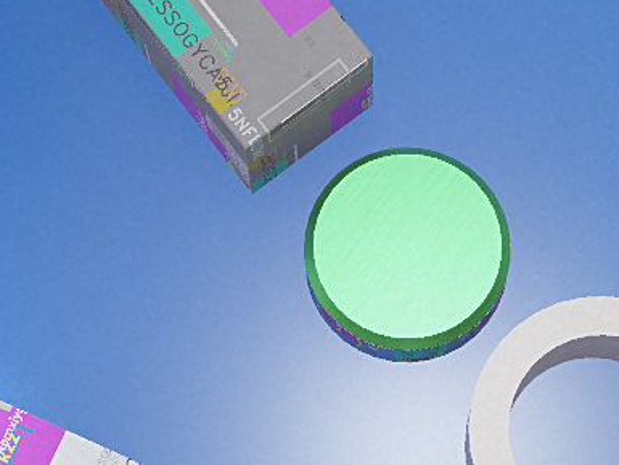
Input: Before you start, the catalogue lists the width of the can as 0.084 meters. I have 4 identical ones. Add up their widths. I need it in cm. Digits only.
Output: 33.6
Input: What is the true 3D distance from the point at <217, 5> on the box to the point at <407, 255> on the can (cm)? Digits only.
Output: 12.8
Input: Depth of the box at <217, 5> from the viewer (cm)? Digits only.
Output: 110.1
